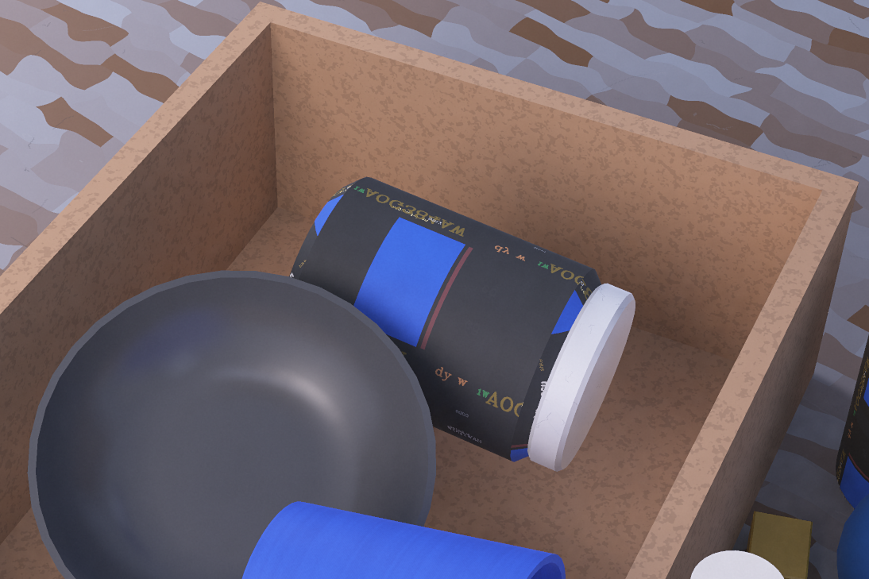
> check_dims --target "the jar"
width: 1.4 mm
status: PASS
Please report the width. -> 1.4 mm can't be right. It looks like about 74 mm.
